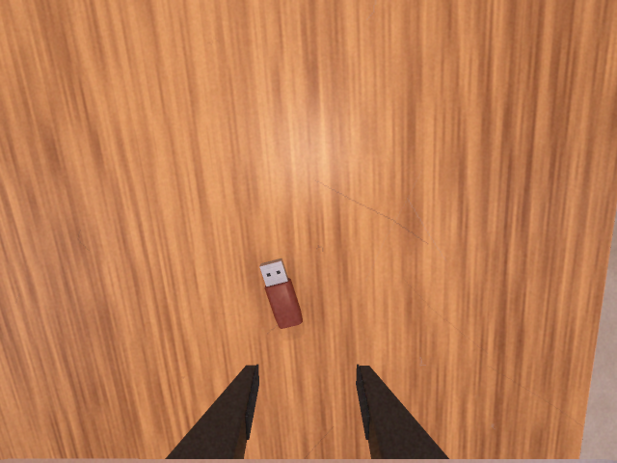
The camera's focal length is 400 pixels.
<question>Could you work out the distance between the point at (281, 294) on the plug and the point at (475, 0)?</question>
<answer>About 16.4 cm</answer>
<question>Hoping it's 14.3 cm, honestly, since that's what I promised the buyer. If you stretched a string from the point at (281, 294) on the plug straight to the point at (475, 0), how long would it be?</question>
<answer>About 16.4 cm</answer>
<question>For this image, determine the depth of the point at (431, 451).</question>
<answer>About 9.4 cm</answer>
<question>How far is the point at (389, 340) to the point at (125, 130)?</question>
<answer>About 17.7 cm</answer>
